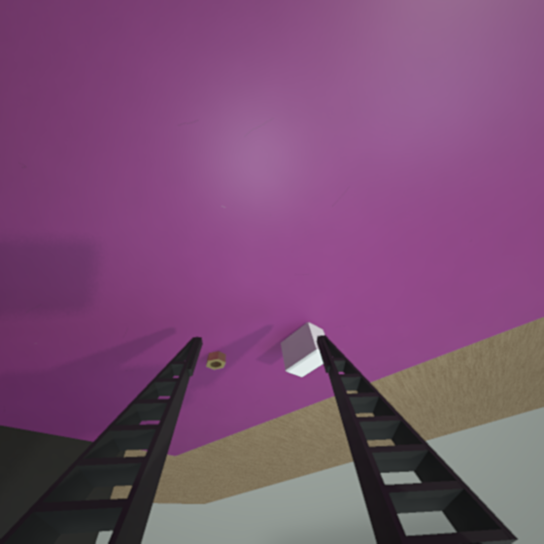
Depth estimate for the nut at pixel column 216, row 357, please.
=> approx. 196 mm
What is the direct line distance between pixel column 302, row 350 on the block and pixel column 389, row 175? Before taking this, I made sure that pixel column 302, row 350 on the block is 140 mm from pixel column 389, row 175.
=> 140 mm
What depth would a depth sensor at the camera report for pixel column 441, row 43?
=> approx. 91 mm
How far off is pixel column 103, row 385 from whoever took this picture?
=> approx. 217 mm
